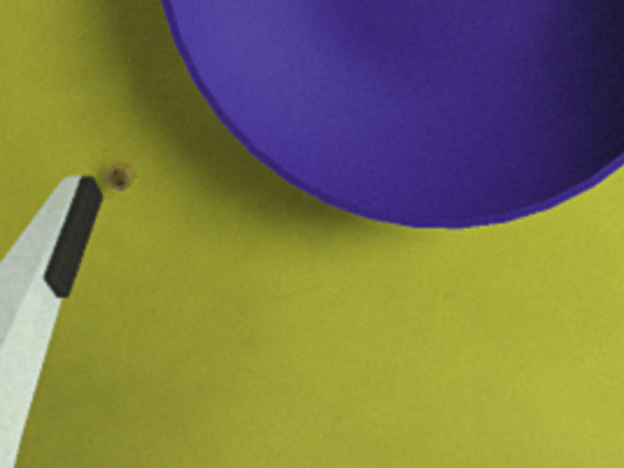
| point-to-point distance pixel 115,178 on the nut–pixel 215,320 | 7 centimetres |
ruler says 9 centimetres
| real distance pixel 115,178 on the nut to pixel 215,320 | 9 centimetres |
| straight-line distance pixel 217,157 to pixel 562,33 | 17 centimetres |
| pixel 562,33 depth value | 27 centimetres |
